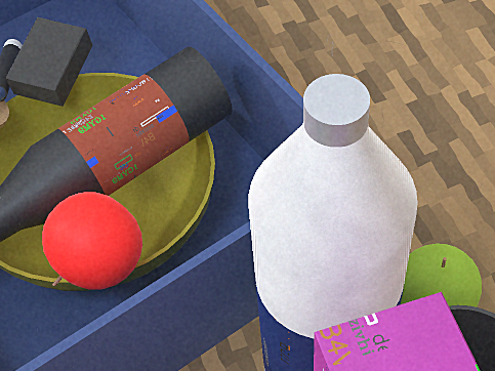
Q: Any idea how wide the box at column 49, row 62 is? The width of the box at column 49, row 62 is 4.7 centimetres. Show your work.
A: True span = 4.7 cm (as stated)
There's nothing to calculate: the width is 4.7 cm.
